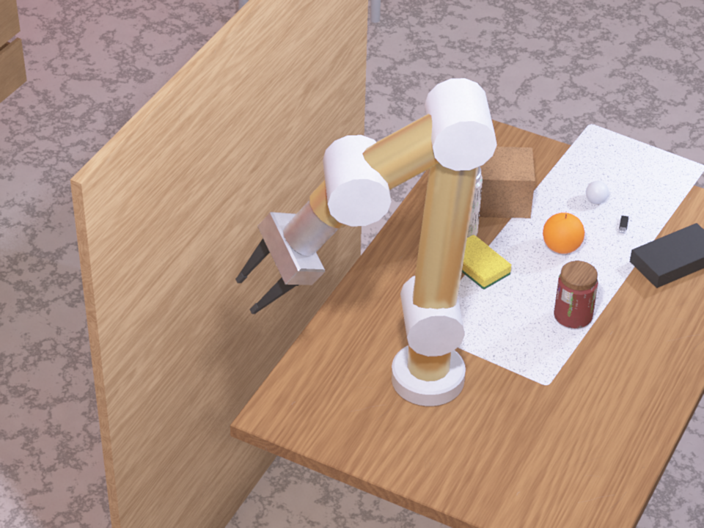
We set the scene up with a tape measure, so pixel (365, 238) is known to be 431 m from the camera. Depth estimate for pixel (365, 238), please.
Roughly 431 centimeters. The 431 m figure must have the wrong number or unit.
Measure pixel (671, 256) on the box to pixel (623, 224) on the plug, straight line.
Around 13 centimeters
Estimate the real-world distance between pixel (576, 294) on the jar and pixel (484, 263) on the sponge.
Around 21 centimeters
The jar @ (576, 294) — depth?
Around 294 centimeters
